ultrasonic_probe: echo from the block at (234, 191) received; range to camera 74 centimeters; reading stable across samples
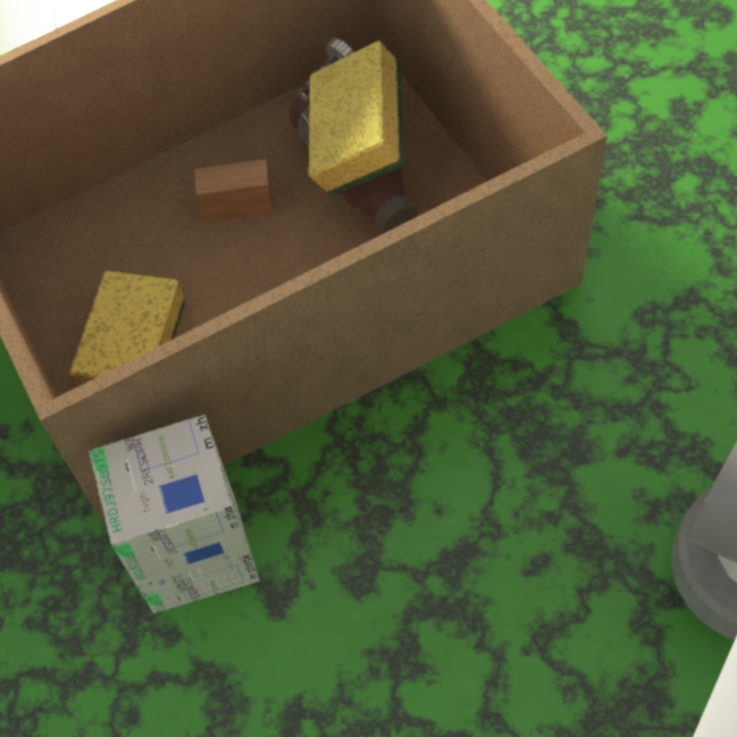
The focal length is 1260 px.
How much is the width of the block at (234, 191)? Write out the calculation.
Depth ~ 74.0 cm (as stated)
Endpoints: (197, 196), (270, 186)
Span in the image = sqrt((270 - 197)**2 + (196 - 186)**2) = 74 px
Real span = depth * span in the image / focal length = 74.0 * 74 / 1260 = 4.3 cm
